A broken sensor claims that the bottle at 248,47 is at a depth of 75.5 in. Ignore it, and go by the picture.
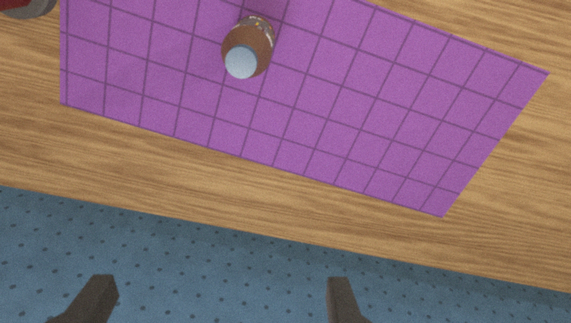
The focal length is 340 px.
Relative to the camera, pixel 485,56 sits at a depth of 17.3 in.
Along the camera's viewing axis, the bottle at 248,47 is 12.9 in out.
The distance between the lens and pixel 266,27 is 15.4 in.
